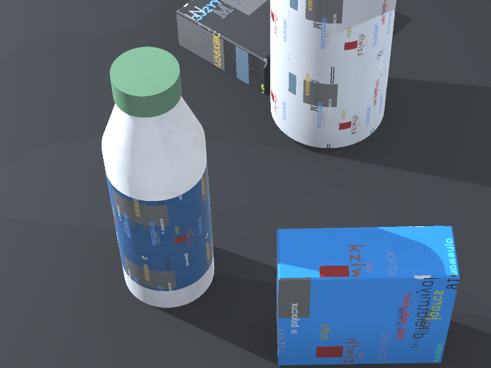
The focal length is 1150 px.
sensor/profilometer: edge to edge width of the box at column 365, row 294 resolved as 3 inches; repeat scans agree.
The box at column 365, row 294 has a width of 3 inches.
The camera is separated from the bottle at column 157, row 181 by 19 inches.
